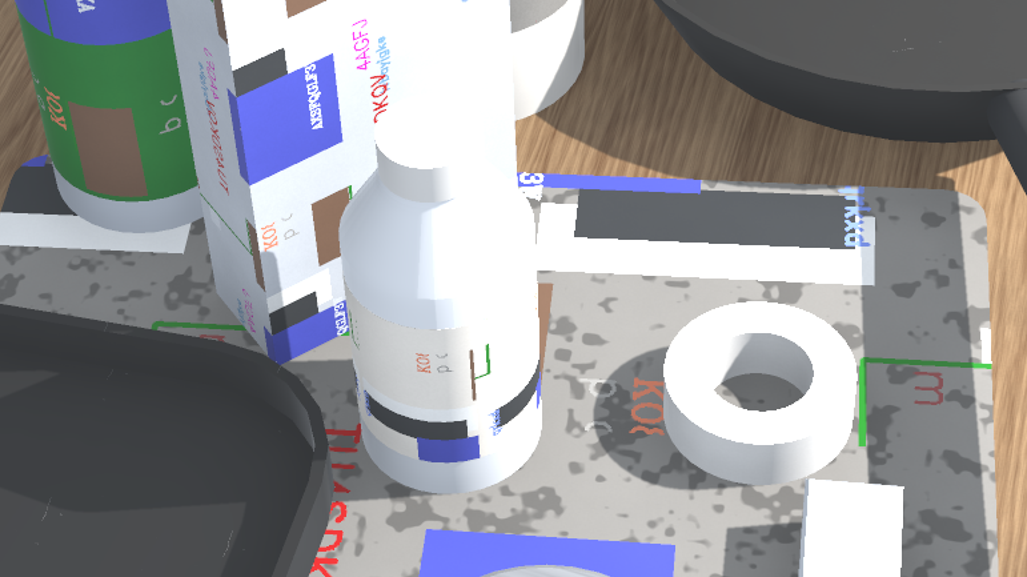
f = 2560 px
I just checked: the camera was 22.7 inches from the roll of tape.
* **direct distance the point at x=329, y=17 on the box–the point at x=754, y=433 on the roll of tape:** 5.3 inches
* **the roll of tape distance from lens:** 22.7 inches
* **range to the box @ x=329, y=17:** 21.9 inches
